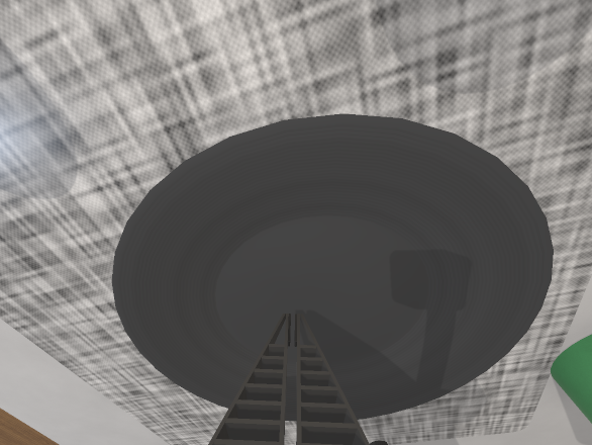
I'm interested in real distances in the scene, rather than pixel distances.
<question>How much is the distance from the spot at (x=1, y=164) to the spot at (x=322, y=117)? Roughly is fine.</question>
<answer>Approx. 0.15m.</answer>
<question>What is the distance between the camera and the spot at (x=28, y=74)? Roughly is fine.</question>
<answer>Approx. 0.1m.</answer>
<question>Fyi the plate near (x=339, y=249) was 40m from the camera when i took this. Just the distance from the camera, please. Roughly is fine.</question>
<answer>That 40m doesn't fit this picture. I'd estimate 0.14m.</answer>
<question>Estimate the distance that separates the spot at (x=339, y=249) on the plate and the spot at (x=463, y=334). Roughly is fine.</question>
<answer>Approx. 0.1m.</answer>
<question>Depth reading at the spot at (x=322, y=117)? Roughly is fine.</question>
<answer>Approx. 0.09m.</answer>
